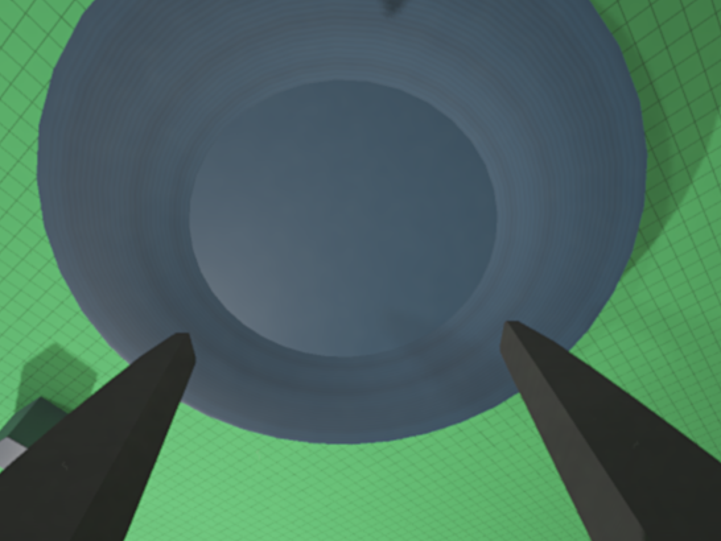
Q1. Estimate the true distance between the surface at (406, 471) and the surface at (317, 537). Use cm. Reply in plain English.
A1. Roughly 10.3cm.

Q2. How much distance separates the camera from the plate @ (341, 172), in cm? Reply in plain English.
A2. Its depth is about 15.7cm.

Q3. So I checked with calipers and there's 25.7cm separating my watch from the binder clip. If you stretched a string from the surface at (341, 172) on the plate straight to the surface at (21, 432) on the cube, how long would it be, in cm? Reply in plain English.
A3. They're about 21.7cm apart.

